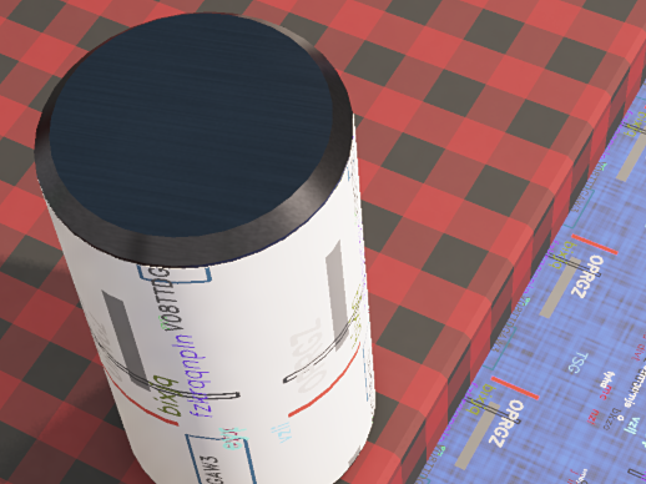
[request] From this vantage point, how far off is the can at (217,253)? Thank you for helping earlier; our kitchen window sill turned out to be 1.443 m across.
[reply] about 0.316 m
